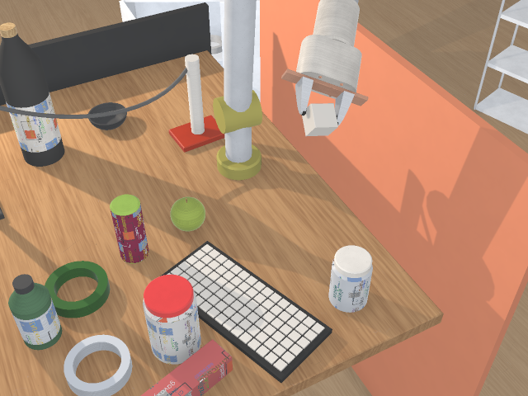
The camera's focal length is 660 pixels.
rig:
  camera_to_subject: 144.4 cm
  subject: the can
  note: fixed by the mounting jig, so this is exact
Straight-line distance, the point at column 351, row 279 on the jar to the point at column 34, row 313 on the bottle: 63.2 cm.
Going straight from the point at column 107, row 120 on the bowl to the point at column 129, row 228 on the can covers 58.5 cm.
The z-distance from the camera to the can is 144.4 cm.
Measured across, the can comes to 6.3 cm.
